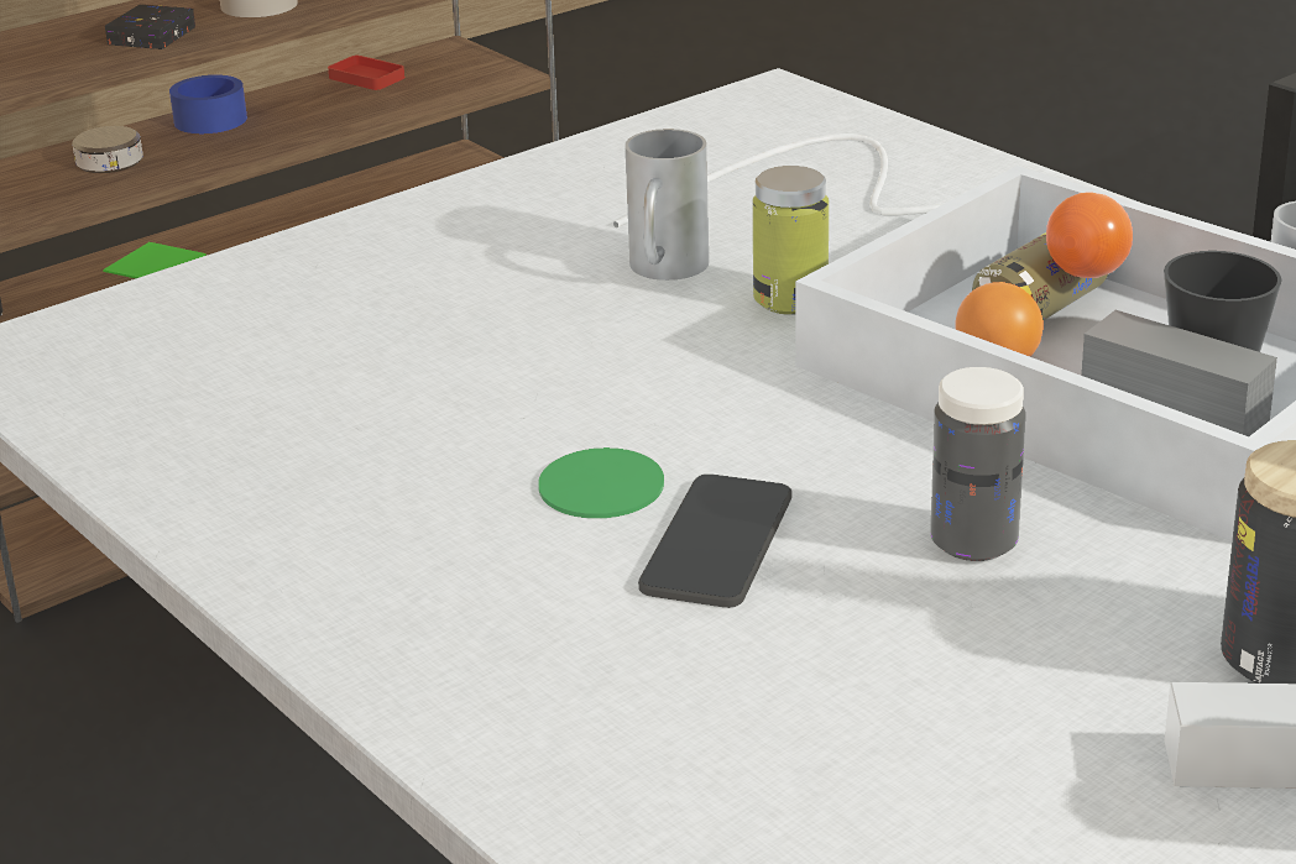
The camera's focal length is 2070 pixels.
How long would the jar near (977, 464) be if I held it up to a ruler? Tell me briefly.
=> 0.13m or so.
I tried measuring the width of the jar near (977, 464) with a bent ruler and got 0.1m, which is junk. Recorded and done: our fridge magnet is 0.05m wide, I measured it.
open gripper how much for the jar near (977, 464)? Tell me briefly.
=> 0.06m, roughly.
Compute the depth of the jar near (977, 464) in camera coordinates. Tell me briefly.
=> Roughly 1.35m from the viewpoint.
